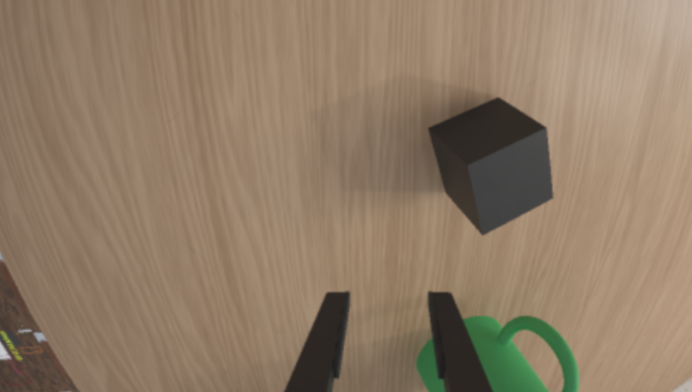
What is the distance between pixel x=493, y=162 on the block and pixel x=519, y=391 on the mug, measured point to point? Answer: Between pixel x=493, y=162 on the block and pixel x=519, y=391 on the mug, the distance is 15.5 cm.
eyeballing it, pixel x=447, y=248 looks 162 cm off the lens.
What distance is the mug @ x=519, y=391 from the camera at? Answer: Along the camera's viewing axis, the mug @ x=519, y=391 is 25.5 cm out.
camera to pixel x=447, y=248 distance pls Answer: Along the camera's viewing axis, pixel x=447, y=248 is 27.3 cm out.
